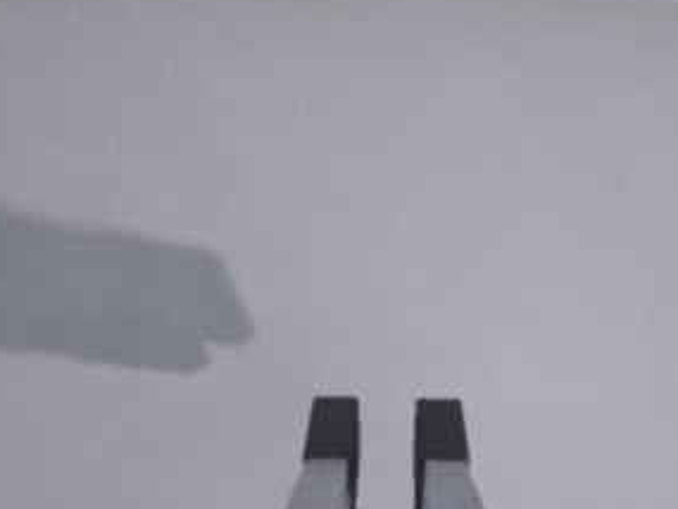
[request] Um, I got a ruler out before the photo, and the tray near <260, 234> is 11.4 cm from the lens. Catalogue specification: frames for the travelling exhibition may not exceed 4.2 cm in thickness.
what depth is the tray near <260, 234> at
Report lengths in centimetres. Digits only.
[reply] 11.4
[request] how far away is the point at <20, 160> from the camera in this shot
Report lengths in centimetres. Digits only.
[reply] 10.1
